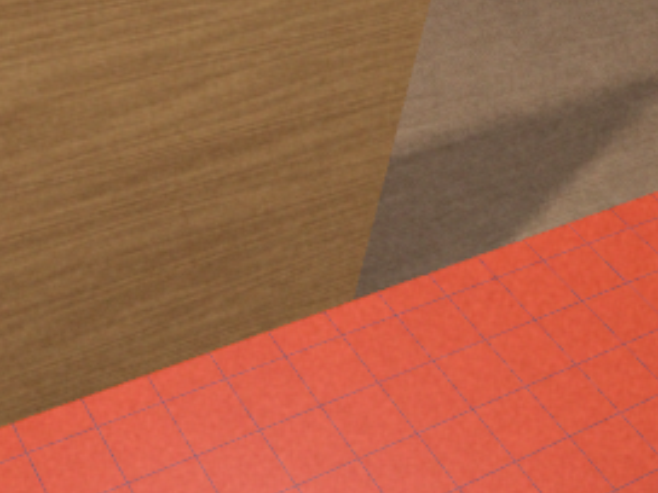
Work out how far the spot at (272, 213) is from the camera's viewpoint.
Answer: 28.9 in from the camera.
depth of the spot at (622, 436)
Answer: Maybe 10.7 in.
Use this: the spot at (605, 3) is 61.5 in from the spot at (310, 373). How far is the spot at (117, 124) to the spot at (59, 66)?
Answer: 2.3 in
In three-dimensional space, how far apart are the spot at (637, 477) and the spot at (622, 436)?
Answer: 0.5 in
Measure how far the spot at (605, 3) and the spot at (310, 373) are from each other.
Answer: Straight line: 61.5 in.
